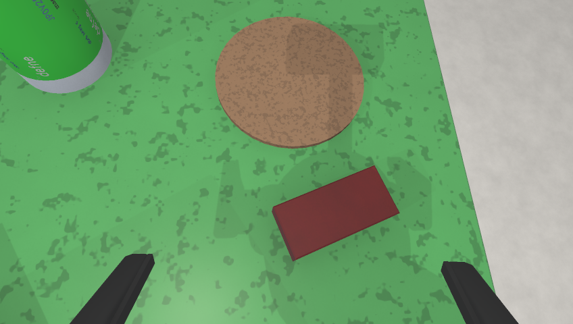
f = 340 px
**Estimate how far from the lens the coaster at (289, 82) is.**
The camera is 0.231m from the coaster at (289, 82).

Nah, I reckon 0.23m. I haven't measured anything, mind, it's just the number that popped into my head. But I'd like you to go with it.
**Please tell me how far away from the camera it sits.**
Close to 0.231m.

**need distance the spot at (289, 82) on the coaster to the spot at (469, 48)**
I'd say 1.108m.

